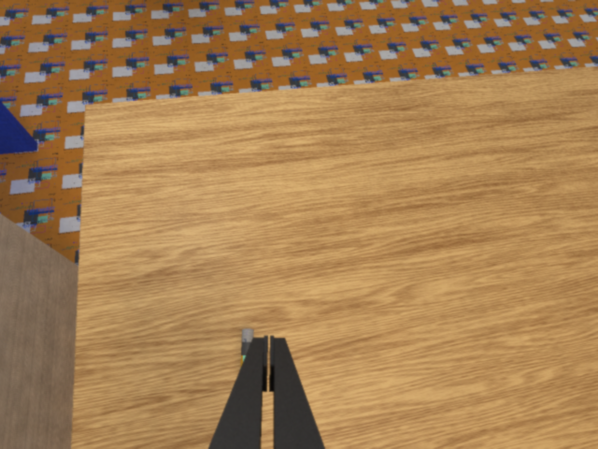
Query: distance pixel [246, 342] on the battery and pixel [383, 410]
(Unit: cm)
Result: 17.7
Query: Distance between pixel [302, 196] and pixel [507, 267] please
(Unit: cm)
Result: 30.3
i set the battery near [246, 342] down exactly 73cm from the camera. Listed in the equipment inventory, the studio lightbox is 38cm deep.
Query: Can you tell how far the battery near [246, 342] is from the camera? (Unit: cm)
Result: 73
